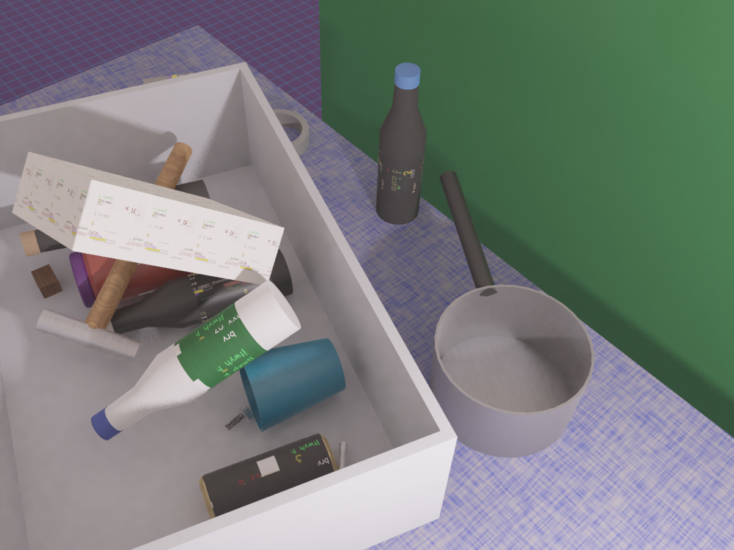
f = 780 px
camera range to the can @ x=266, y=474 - 30.6 in
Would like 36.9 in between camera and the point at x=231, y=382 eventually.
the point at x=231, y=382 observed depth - 35.7 in
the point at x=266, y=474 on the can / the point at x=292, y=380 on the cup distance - 4 in
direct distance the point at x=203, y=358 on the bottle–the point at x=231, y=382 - 5.3 in
